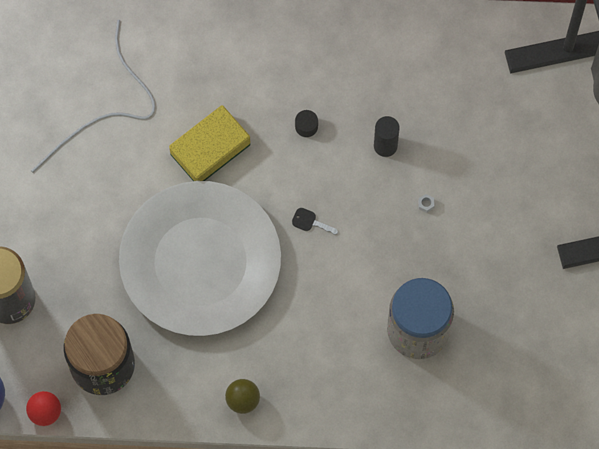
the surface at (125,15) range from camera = 3 metres
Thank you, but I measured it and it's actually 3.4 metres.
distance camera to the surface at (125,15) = 3.4 metres
